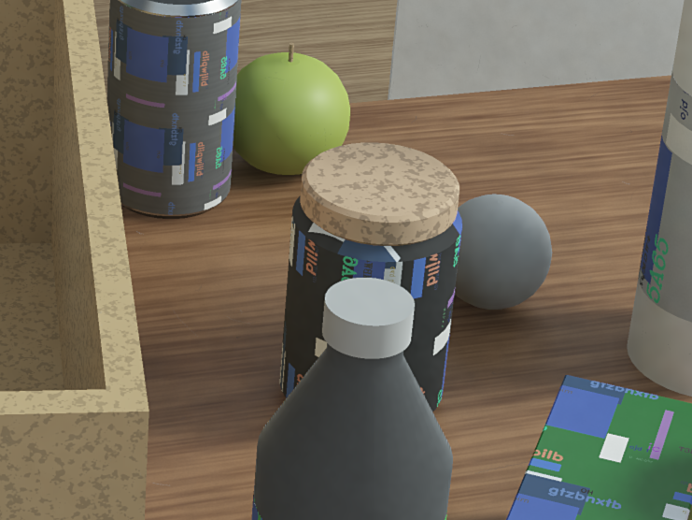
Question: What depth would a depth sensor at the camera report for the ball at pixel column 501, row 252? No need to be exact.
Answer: The scene depth at the ball at pixel column 501, row 252 is 45 inches.

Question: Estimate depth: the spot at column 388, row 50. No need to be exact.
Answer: The spot at column 388, row 50 sits 139 inches from the camera.

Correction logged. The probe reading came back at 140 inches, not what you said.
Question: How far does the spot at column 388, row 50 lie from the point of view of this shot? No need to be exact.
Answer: The spot at column 388, row 50 sits 140 inches from the camera.

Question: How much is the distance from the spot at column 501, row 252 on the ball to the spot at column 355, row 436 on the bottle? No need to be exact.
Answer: The straight-line distance between the spot at column 501, row 252 on the ball and the spot at column 355, row 436 on the bottle is 14 inches.

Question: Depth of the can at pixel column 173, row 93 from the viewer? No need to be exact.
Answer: The camera is separated from the can at pixel column 173, row 93 by 47 inches.

